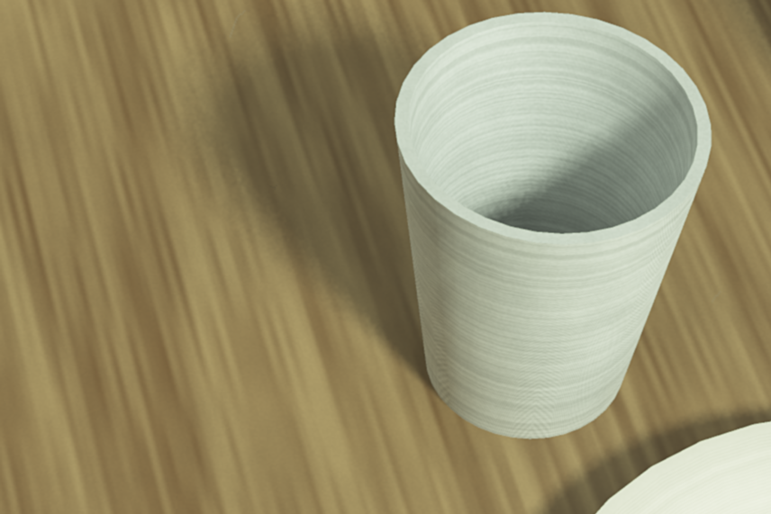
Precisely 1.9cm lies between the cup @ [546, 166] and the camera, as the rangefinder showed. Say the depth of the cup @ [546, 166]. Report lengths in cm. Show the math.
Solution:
1.9cm can't be right, so I'll go by the picture.
True size: about 6.7 cm
Endpoints: (401, 169), (664, 272)
Size in pixels = sqrt((664 - 401)^2 + (272 - 169)^2) = 282 px
Focal length: about 2590 px
Depth = focal length * true size / size in pixels = 2590 * 6.7 / 282 = 61.5 cm
